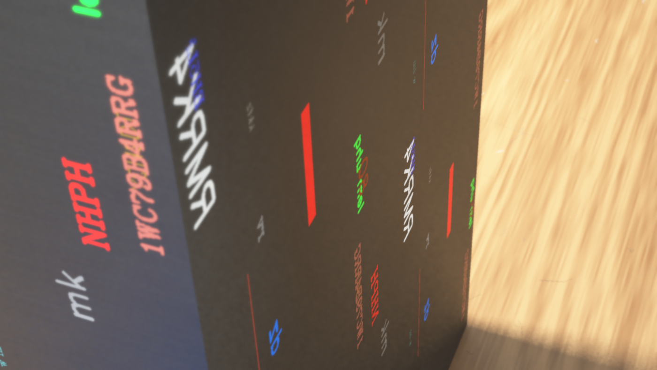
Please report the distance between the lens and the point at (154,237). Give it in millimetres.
Around 200mm.
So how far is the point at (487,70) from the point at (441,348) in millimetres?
Around 203mm.
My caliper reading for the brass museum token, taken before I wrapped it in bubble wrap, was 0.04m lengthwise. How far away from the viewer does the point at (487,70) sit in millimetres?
Around 601mm.
